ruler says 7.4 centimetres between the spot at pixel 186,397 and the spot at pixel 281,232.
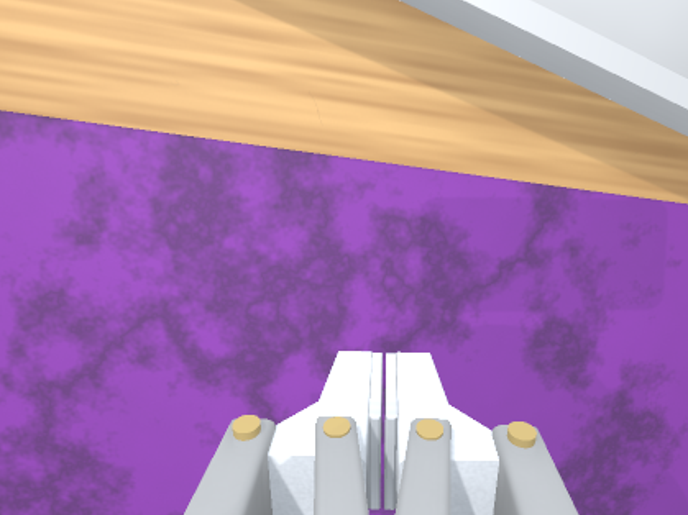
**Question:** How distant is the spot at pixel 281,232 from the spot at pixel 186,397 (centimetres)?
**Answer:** 7.4 centimetres

